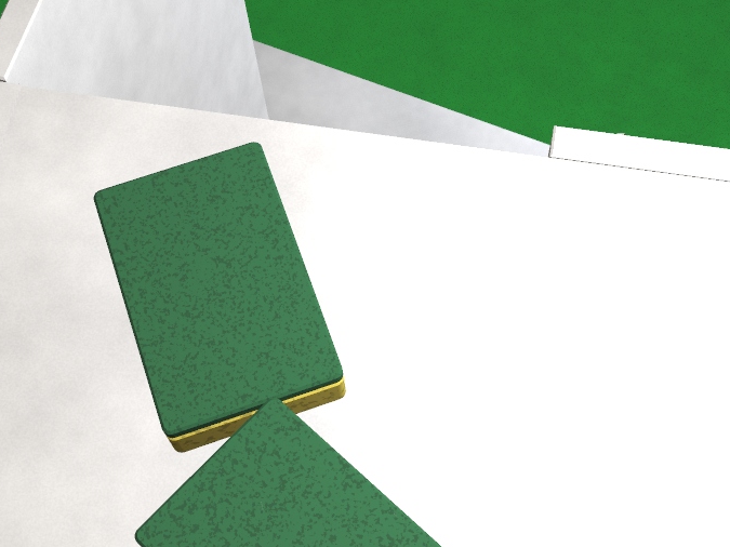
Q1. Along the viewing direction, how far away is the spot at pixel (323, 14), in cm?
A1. 221.8 cm.

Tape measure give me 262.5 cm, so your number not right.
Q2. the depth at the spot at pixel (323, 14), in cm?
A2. 262.5 cm.

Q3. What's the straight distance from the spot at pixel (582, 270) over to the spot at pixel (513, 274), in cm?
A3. 3 cm.

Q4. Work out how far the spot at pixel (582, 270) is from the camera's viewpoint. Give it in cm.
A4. 54.6 cm.

